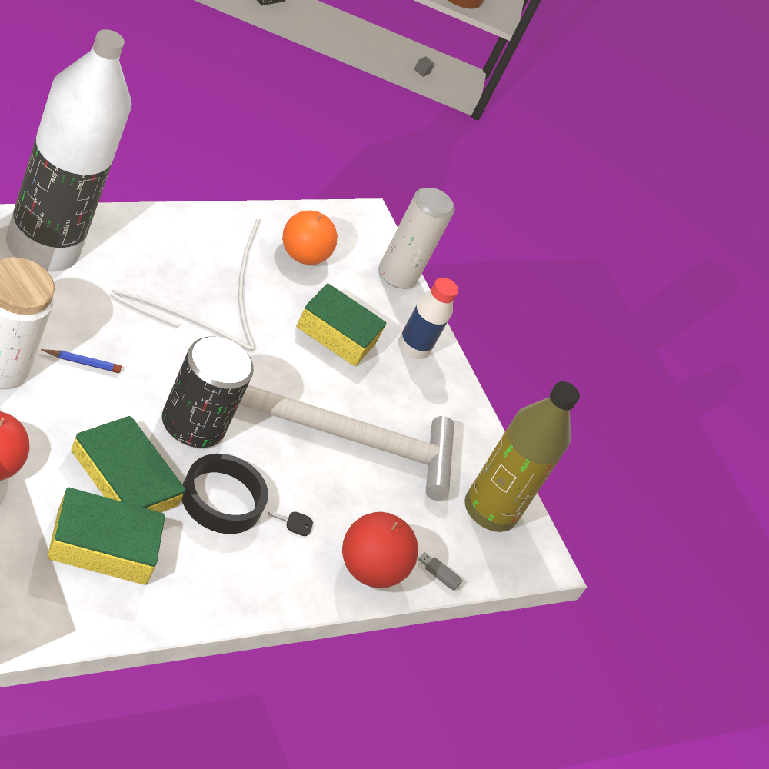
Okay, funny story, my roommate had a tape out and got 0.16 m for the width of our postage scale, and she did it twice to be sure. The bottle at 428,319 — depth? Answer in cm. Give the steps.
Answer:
True size ≈ 4.3 cm
Edges: (414, 309), (445, 326)
Apparent size = √((445 - 414)² + (326 - 309)²) = 35 px
Focal length ≈ 1850 px
Distance = focal length × true size / apparent size = 1850 × 4.3 / 35 = 227.3 cm
